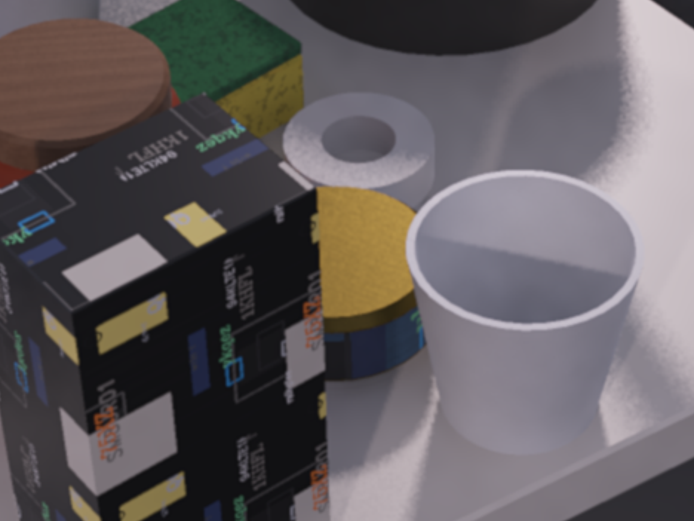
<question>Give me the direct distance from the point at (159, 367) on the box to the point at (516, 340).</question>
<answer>5.9 inches</answer>
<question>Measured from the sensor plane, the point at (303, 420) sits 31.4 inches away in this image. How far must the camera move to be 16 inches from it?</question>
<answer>15.4 inches</answer>
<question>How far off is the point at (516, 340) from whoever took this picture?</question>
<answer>32.5 inches</answer>
